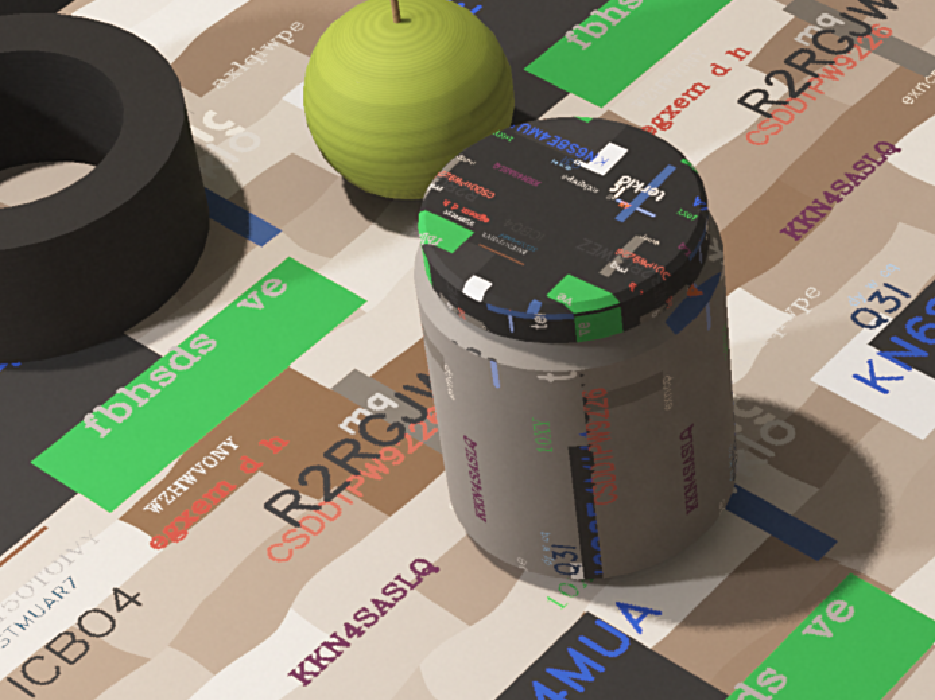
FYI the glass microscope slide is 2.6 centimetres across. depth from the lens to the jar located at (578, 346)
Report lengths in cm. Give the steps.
Actual size: about 8.4 cm
Edge pixels: (429, 372), (728, 323)
Size in pixels = sqrt((728 - 429)^2 + (372 - 323)^2) = 303 px
Focal length: about 3120 px
Distance = focal length * actual size / size in pixels = 3120 * 8.4 / 303 = 86.5 cm
